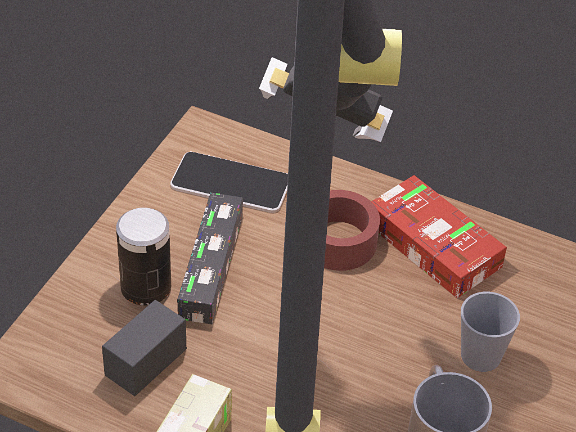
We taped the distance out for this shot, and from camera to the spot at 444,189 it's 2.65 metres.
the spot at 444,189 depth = 2.65 metres
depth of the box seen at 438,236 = 1.51 metres
